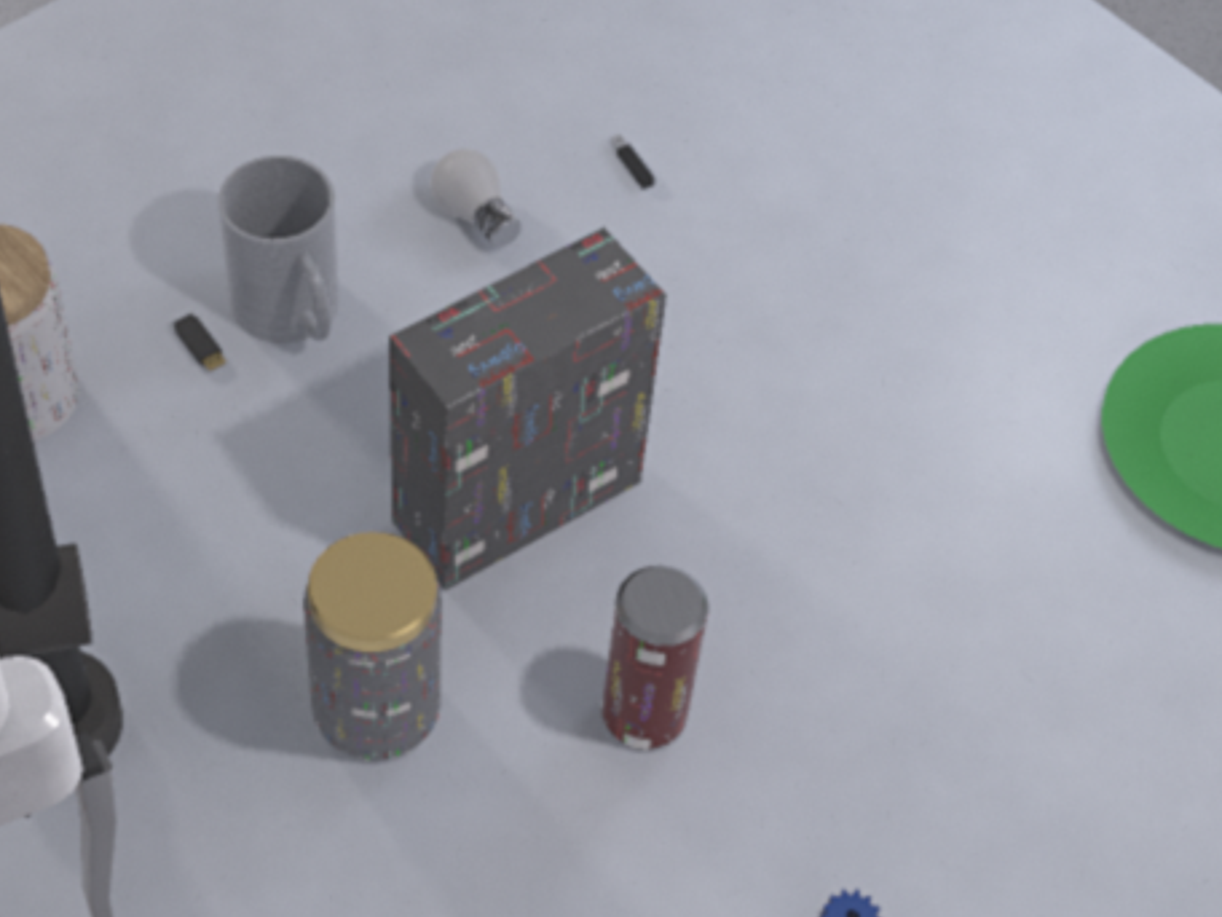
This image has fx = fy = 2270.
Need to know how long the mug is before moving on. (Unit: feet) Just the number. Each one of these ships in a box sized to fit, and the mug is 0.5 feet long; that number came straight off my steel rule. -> 0.5
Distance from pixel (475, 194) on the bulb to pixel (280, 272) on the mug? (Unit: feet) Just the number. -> 0.7
